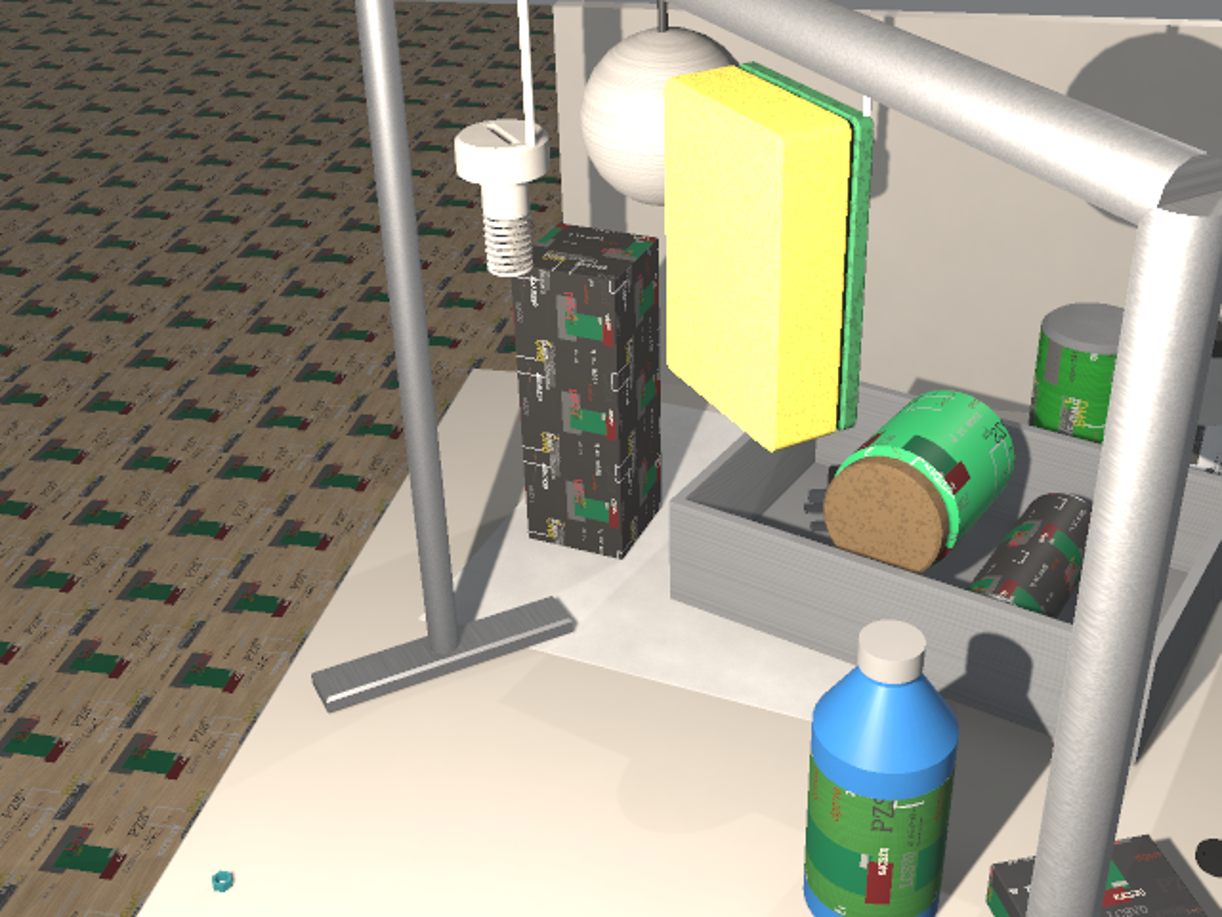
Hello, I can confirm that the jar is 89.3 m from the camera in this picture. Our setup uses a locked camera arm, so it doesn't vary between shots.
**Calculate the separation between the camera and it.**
About 89.3 centimeters, going by the photo. Is 89.3 m a typo?

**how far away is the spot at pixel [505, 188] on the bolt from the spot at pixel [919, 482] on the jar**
About 37.7 centimeters apart.

